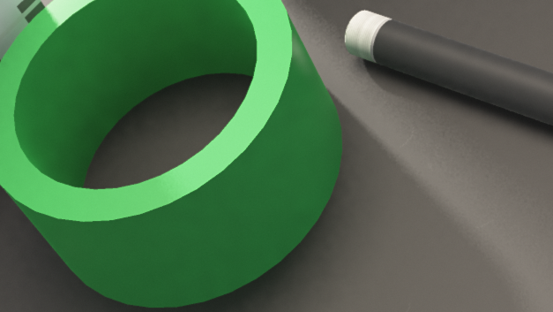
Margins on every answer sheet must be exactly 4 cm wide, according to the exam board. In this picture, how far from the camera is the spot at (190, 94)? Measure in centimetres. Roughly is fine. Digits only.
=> 52
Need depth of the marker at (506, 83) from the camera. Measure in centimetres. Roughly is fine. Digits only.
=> 47
